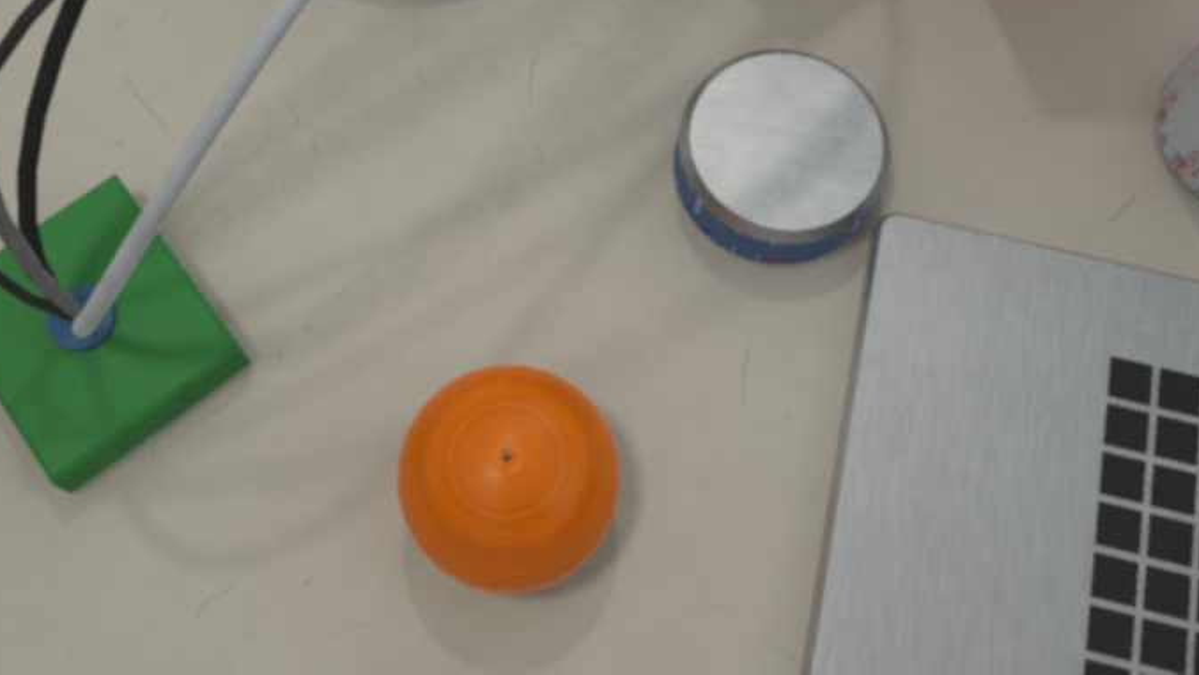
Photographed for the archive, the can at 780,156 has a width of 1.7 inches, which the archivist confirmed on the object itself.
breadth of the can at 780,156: 1.7 inches
